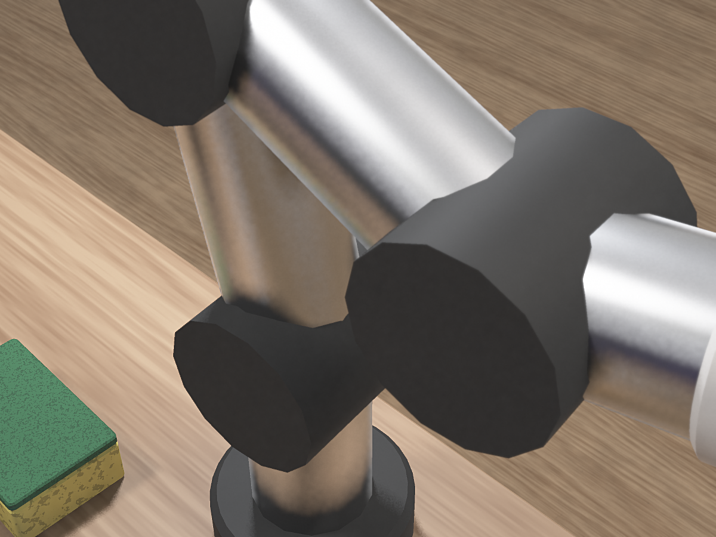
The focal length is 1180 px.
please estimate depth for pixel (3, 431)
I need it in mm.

634 mm

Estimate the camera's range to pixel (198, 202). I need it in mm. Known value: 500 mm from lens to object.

500 mm

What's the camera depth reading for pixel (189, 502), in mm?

679 mm

